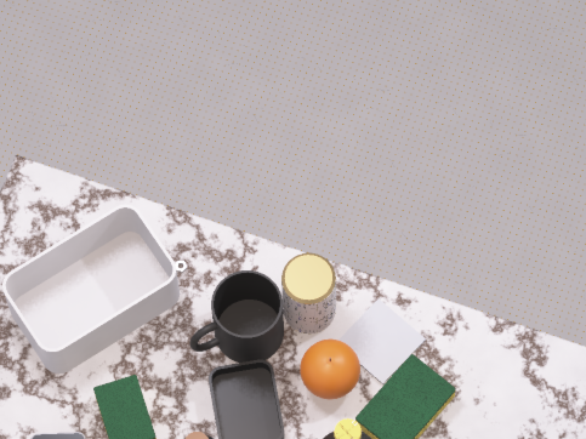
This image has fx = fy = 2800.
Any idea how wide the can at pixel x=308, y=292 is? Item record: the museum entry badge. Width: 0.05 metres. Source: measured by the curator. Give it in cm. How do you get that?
Depth ≈ 338.8 cm
Endpoints: (283, 293), (335, 293)
Size in the image = 335 - 283 = 52 px
Actual size = depth × size in the image / focal length = 338.8 × 52 / 2800 = 6.3 cm
